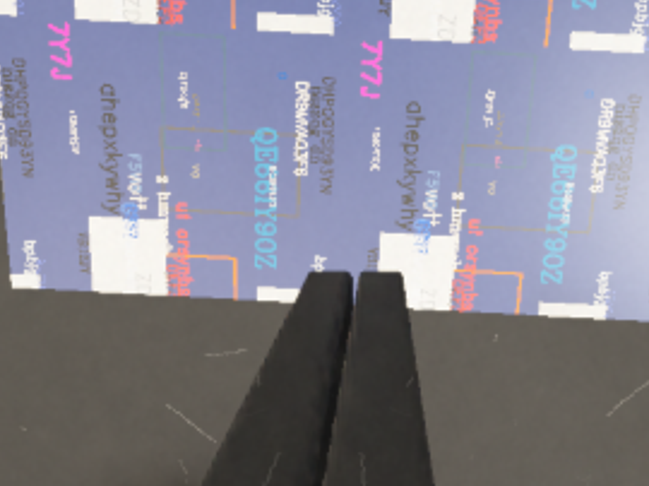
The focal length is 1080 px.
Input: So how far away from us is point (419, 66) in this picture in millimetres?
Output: 232 mm
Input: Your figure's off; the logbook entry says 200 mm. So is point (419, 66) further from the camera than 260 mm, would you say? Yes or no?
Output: no
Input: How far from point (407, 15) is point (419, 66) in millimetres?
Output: 10 mm
